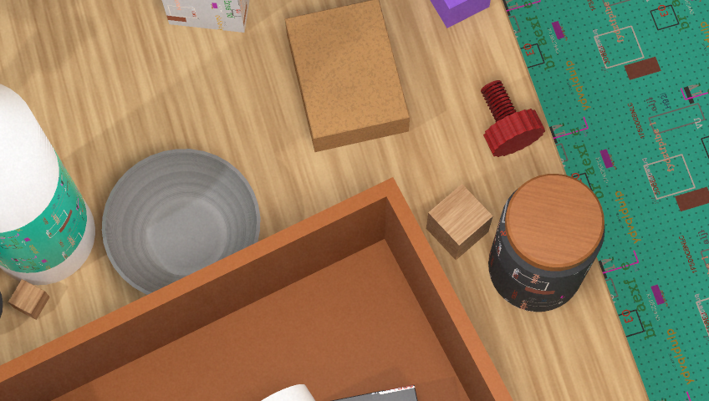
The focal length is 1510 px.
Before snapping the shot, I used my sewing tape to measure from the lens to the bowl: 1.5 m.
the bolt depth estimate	1.472 m
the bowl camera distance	1.5 m
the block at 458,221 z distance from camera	1.444 m
